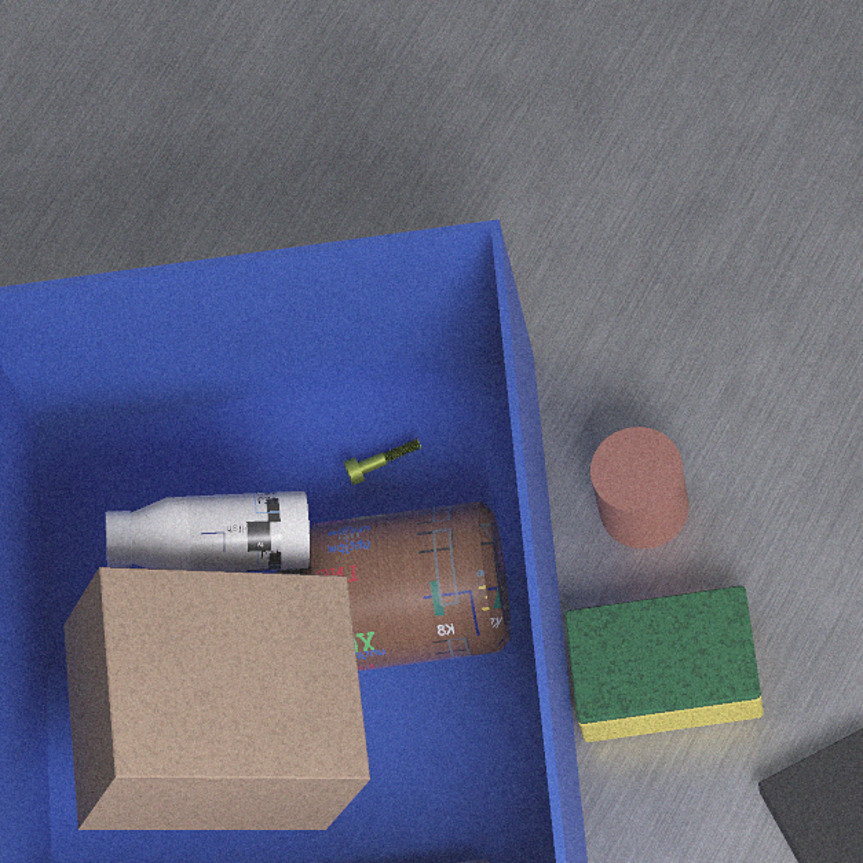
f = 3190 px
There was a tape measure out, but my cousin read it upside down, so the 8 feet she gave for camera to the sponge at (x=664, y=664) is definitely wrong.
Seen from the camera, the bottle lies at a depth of 6 feet.
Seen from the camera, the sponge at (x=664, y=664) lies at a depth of 6 feet.
